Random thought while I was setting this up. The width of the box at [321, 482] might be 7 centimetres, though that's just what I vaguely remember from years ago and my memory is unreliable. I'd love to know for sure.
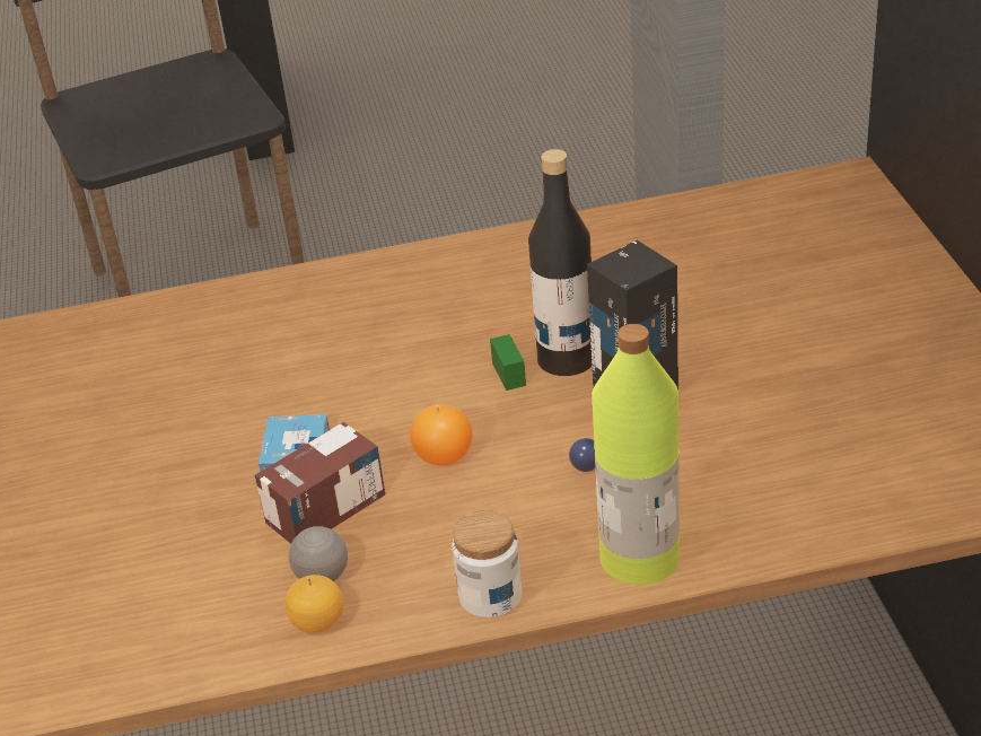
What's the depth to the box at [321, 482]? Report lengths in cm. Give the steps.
True span: about 9.8 cm
Edges: (300, 449), (343, 520)
Span in the image = sqrt((343 - 300)^2 + (520 - 449)^2) = 83 px
Focal length: about 1620 px
Distance = focal length * true span / span in the image = 1620 * 9.8 / 83 = 191.3 cm
